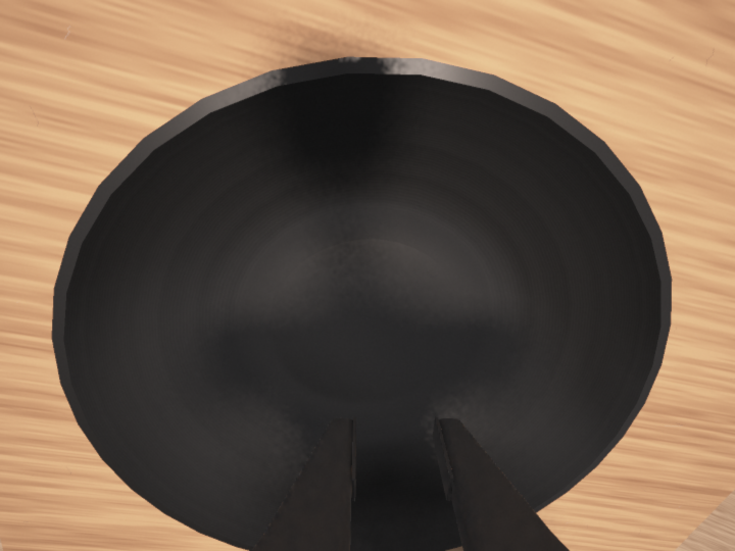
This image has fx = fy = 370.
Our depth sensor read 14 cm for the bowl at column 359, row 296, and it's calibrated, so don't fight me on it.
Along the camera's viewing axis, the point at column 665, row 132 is 12.5 cm out.
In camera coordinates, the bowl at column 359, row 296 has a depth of 14 cm.
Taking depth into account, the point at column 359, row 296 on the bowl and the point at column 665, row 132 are 11.7 cm apart.
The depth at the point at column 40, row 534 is 19.2 cm.
